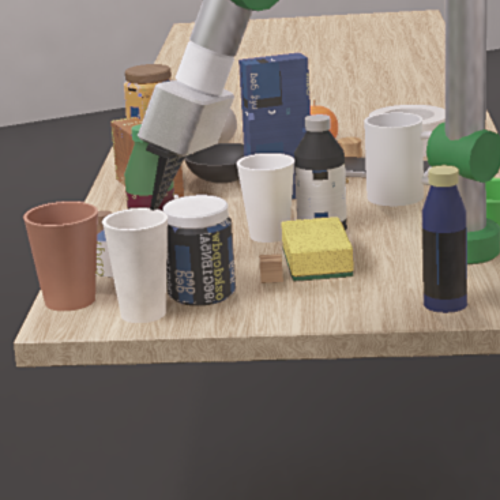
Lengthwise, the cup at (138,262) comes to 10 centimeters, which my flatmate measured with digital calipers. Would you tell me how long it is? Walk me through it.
True span ≈ 10.0 cm (as stated)
So the length is 10.0 cm.
